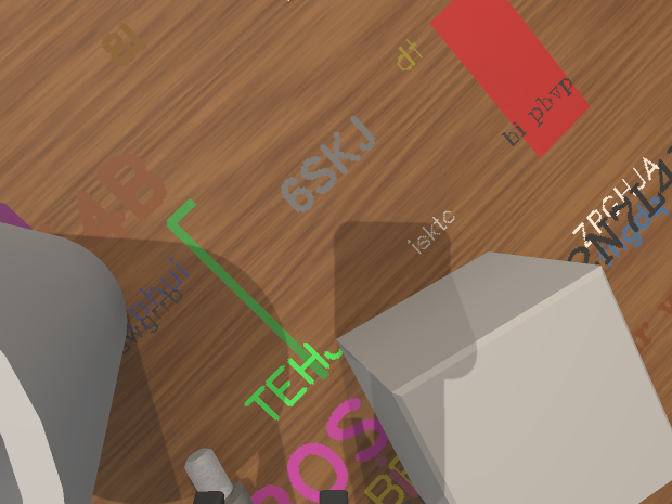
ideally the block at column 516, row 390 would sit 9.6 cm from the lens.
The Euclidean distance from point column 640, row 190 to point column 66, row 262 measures 16.8 cm.
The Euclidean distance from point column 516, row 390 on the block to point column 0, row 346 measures 9.9 cm.
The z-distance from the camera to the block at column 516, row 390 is 11.8 cm.
